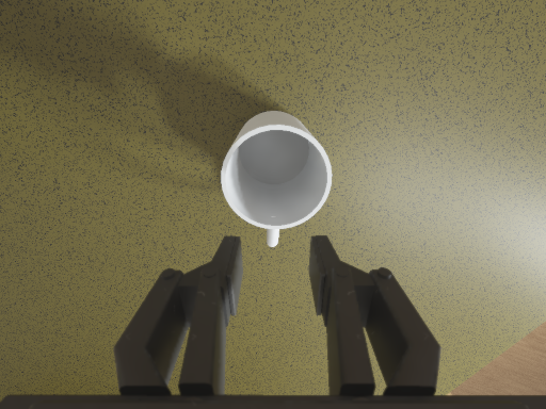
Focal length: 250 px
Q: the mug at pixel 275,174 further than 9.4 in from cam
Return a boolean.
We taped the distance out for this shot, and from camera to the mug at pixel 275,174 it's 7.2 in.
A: false
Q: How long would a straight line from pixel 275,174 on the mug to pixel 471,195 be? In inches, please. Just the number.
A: 6.2
